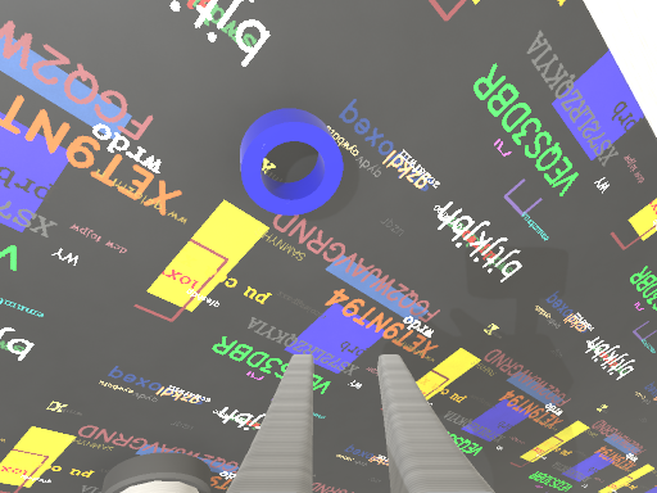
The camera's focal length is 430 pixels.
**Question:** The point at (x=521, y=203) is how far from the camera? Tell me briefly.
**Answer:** The distance from the camera to the point at (x=521, y=203) is 28.1 centimetres.

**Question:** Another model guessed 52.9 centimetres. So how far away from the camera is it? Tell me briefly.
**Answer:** The camera sees the point at (x=521, y=203) at a depth of 28.1 centimetres.

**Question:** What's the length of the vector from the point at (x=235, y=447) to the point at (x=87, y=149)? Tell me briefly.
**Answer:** A string stretched from the point at (x=235, y=447) to the point at (x=87, y=149) would measure 28.4 centimetres.

